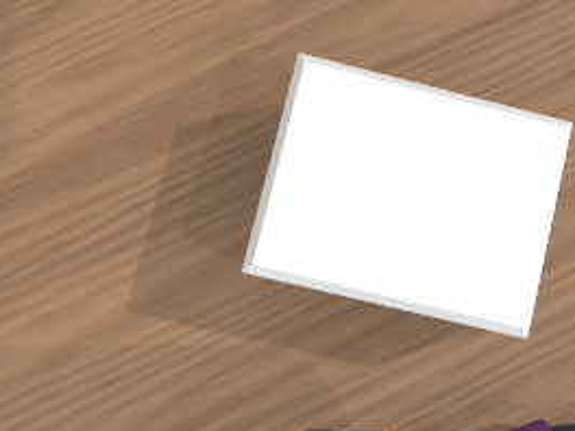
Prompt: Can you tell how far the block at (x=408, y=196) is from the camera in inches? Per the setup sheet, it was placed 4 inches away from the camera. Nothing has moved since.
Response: 4 inches

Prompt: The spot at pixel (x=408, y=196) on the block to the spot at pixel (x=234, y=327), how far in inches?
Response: 1.7 inches

